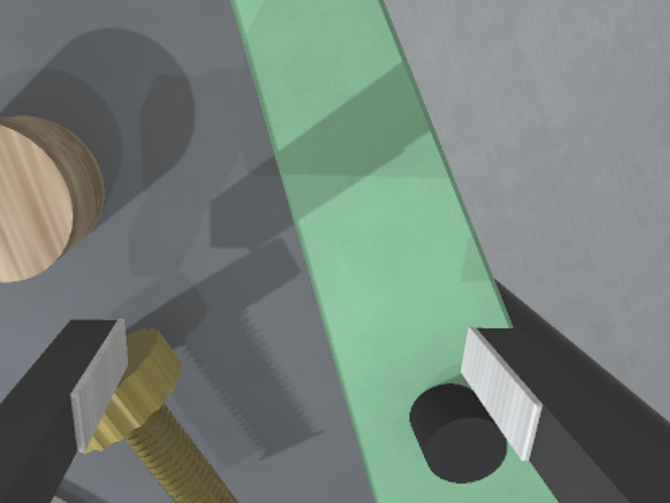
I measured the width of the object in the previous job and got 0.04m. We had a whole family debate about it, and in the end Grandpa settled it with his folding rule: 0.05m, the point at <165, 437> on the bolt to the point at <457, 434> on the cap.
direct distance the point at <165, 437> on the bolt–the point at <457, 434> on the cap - 0.05m
